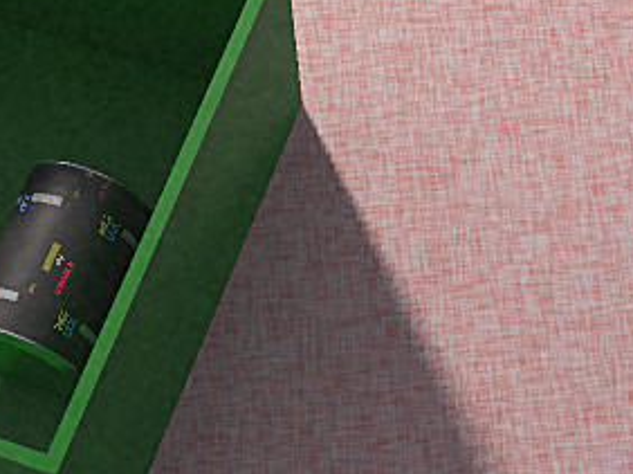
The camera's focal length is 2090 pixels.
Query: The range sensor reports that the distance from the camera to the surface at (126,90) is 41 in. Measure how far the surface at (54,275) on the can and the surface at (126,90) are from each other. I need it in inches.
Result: Approximately 5.5 in.
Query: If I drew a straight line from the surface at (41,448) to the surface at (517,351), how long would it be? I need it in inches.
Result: Approximately 8.8 in.
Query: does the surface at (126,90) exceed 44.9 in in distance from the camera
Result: No.
